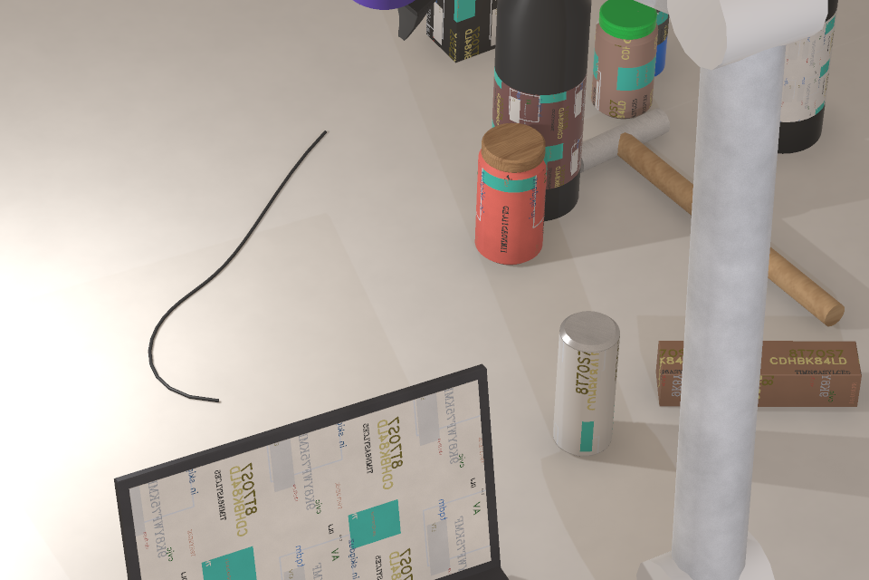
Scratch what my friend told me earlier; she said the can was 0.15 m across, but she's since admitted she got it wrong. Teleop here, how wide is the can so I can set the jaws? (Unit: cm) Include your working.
Depth ≈ 295.3 cm
Endpoints: (556, 381), (616, 386)
Size in pixels = sqrt((616 - 556)^2 + (386 - 381)^2) = 60 px
Focal length ≈ 3350 px
Actual size = depth * size in pixels / focal length = 295.3 * 60 / 3350 = 5.3 cm
